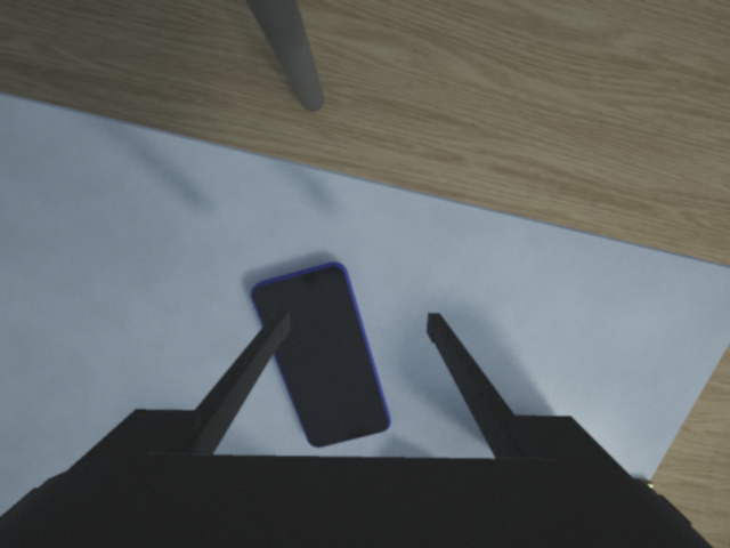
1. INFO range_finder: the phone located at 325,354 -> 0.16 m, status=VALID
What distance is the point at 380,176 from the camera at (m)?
0.792
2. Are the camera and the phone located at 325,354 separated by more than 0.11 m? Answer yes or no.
Yes
